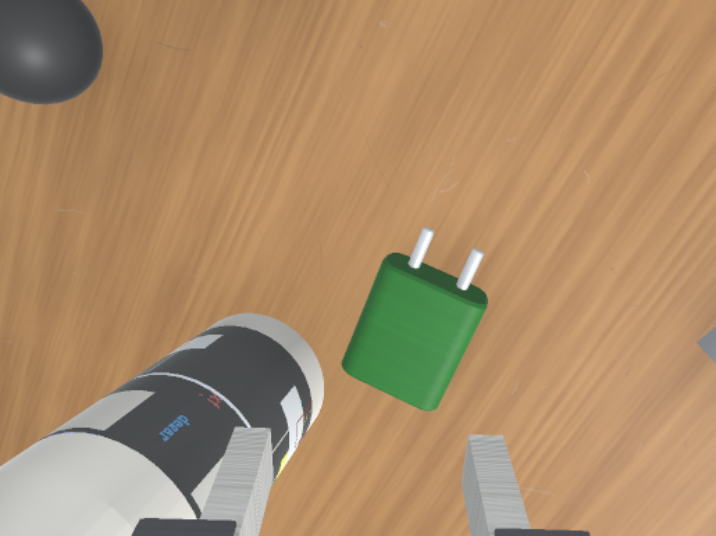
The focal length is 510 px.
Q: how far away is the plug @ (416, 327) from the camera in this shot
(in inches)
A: 7 inches
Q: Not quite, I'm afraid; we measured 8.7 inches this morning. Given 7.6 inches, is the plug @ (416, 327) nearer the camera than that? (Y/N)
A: N
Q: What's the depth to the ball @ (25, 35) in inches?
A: 8.3 inches
